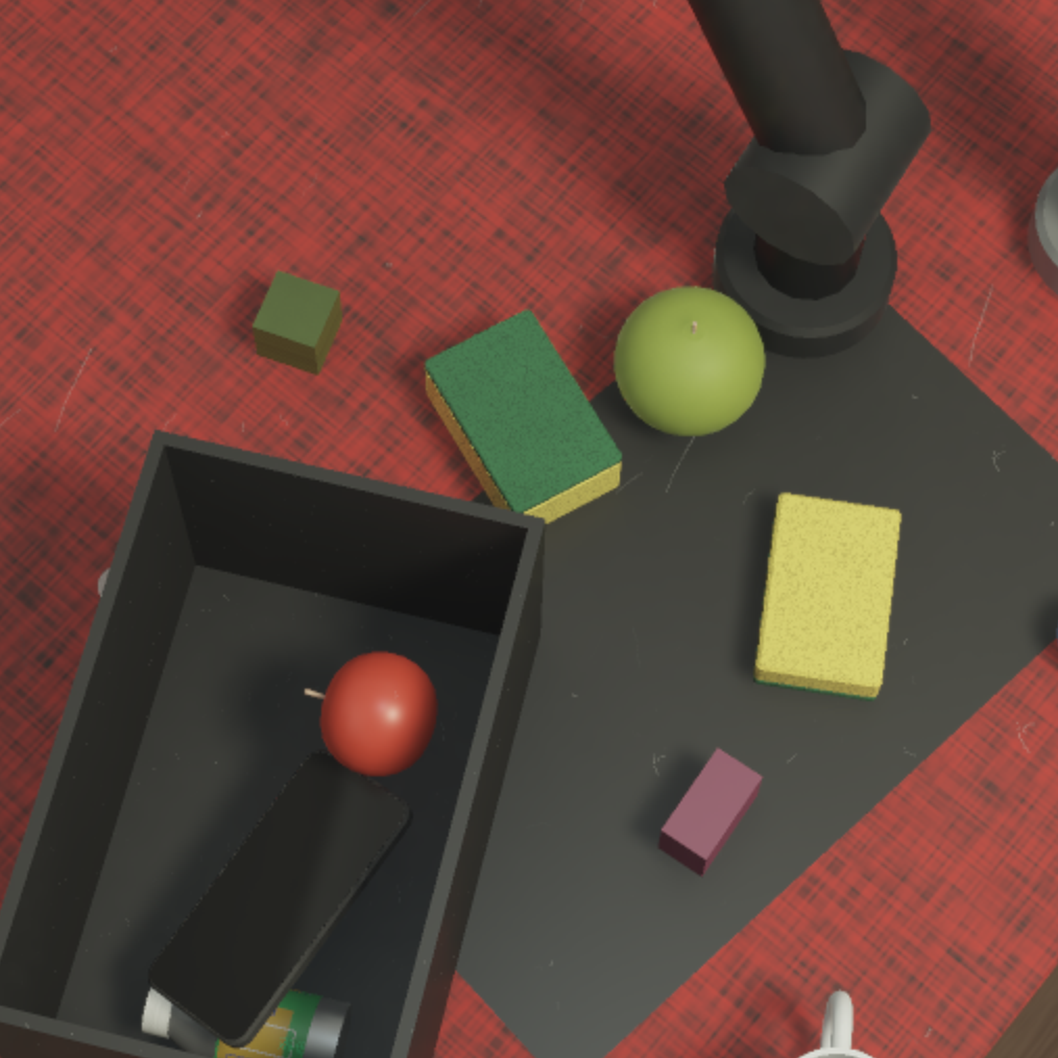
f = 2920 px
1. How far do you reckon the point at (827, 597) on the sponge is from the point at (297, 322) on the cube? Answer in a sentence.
The 3D distance between the point at (827, 597) on the sponge and the point at (297, 322) on the cube comes to 33 cm.
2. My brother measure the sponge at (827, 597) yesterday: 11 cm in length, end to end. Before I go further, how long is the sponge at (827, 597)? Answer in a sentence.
The span of the sponge at (827, 597) along its longest direction is 11 cm.
